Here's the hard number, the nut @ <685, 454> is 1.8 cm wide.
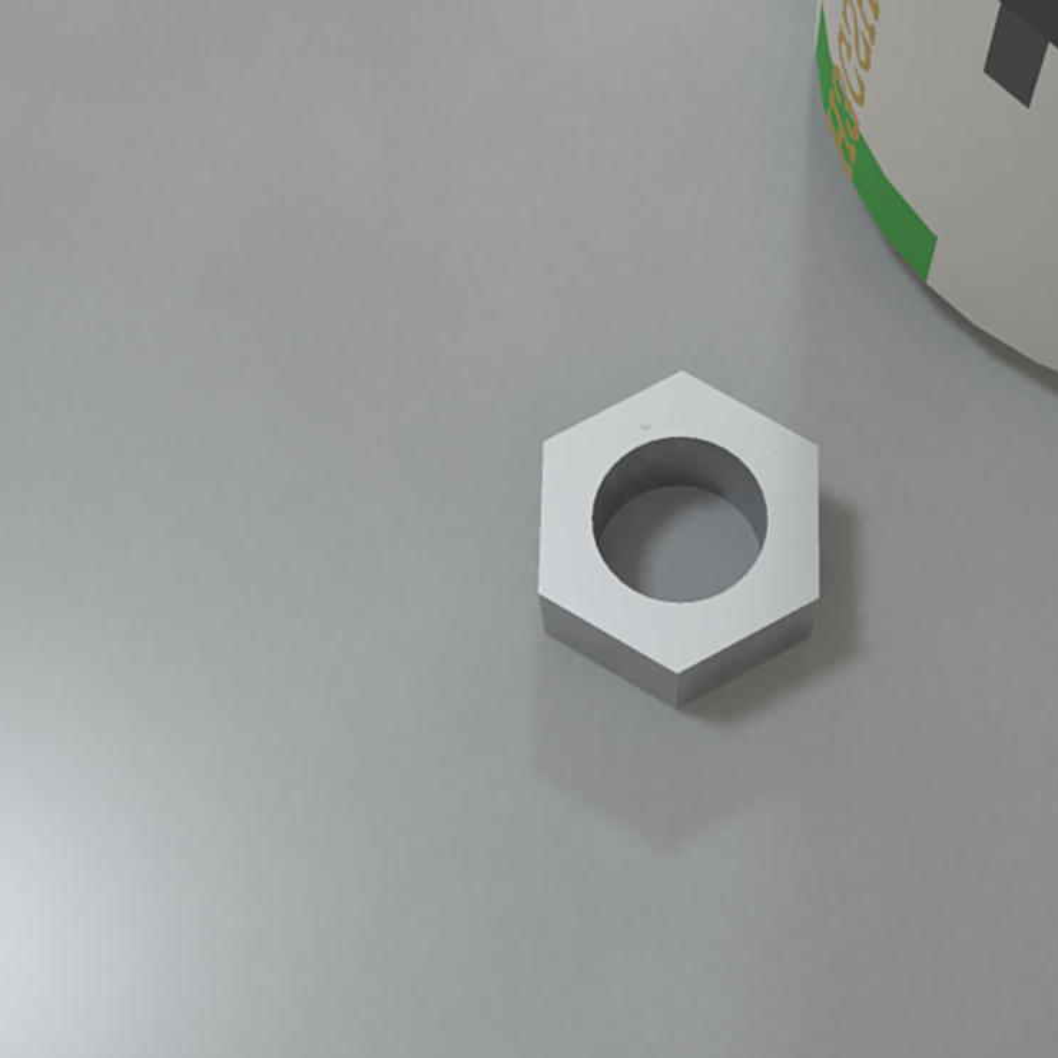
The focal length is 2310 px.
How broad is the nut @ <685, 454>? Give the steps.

True span ≈ 1.8 cm (from the question)
There's nothing to calculate: the width is 1.8 cm.
